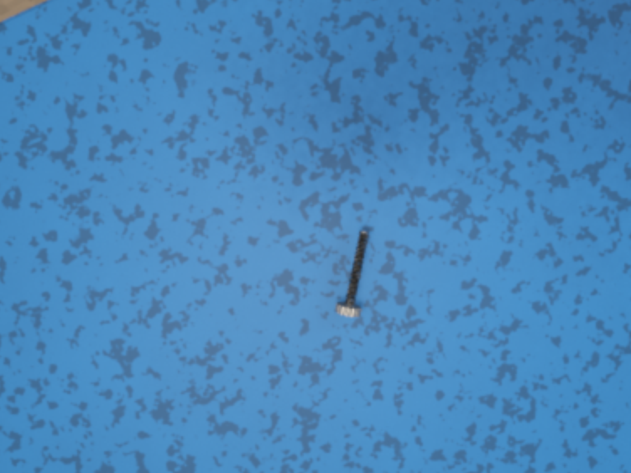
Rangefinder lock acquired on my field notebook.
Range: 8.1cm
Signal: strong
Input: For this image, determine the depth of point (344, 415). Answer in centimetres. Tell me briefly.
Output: Around 36.3cm.
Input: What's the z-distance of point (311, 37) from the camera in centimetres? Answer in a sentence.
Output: It's 34.3cm away.
